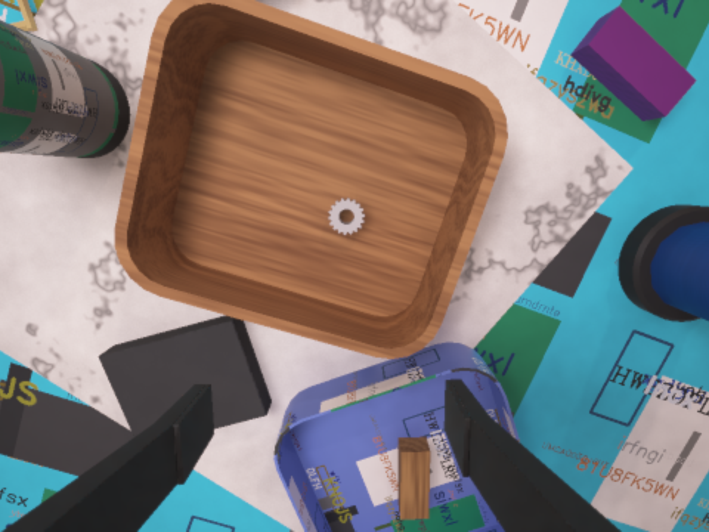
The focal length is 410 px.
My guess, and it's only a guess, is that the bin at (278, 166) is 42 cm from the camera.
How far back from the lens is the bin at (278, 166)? Approx. 30.2 cm.
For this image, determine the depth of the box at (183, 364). Approx. 31.4 cm.
